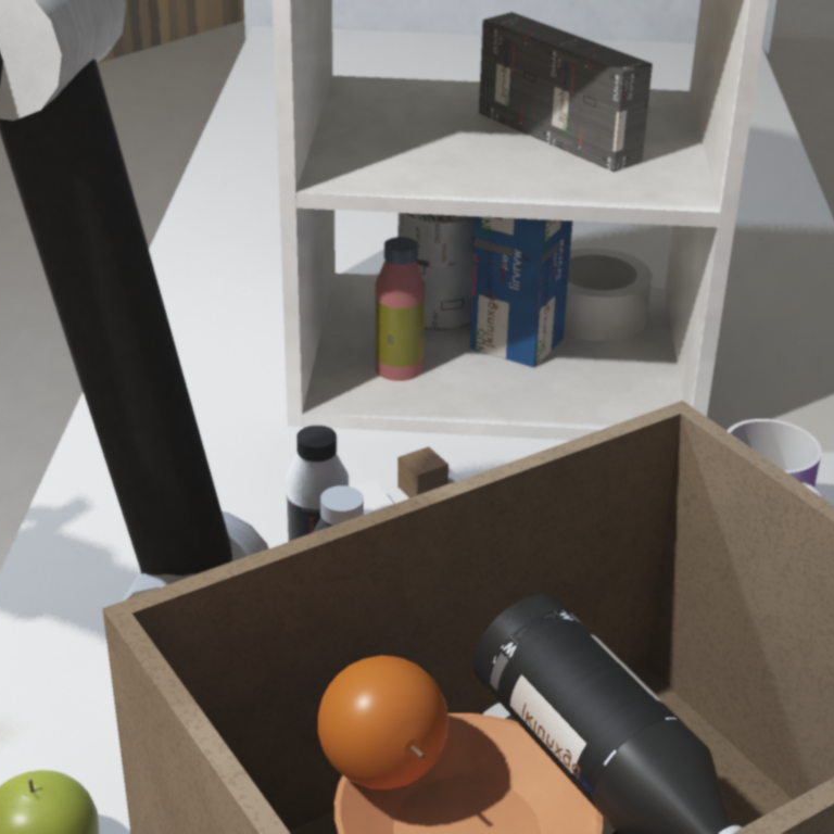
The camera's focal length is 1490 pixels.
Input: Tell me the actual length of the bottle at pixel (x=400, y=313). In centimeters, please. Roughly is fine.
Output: close to 13cm
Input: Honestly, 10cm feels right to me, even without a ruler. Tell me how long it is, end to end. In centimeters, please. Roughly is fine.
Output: I make the bottle at pixel (x=400, y=313) about 13cm.
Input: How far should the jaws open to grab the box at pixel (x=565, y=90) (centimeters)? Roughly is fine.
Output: My estimate is 9cm.
